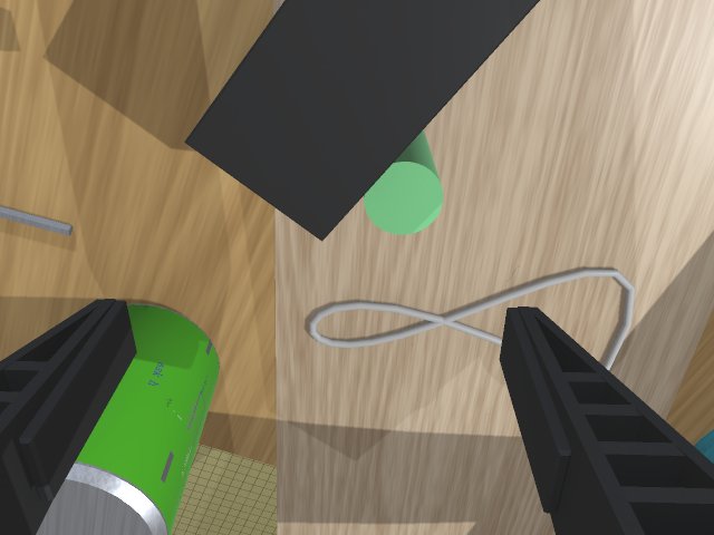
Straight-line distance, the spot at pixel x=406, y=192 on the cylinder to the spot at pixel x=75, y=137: 6 inches.
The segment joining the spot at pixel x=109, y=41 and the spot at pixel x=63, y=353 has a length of 7 inches.
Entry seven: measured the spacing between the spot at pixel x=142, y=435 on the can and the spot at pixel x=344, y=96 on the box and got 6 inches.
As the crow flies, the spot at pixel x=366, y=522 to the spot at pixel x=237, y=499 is 54 inches.
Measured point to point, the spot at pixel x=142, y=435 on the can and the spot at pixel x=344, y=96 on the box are 6 inches apart.
